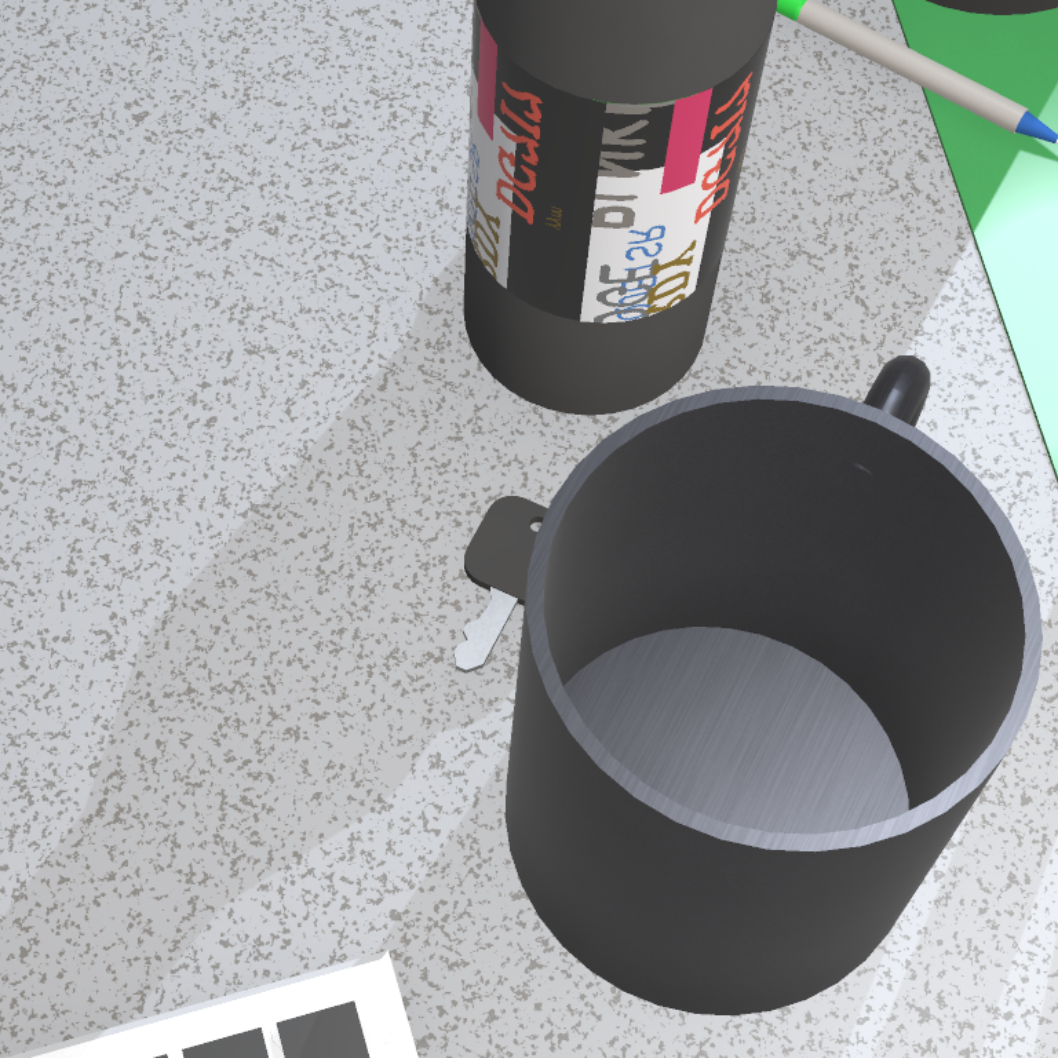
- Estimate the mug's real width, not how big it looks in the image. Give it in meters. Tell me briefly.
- Close to 0.087 m.
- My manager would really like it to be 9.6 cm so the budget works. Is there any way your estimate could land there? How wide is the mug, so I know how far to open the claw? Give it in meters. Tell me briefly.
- Close to 0.087 m.
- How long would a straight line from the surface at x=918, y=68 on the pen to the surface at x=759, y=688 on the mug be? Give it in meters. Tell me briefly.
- About 0.182 m.
